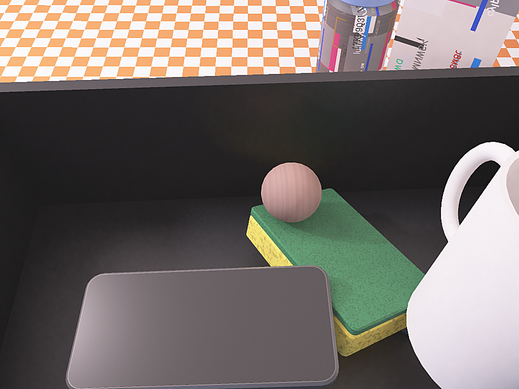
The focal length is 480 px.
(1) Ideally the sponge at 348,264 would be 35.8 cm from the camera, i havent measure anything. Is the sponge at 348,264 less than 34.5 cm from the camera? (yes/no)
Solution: Yes.
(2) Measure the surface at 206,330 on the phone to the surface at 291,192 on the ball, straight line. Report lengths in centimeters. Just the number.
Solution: 9.7
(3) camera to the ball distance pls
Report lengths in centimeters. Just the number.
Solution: 29.6
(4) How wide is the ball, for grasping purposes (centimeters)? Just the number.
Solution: 3.9
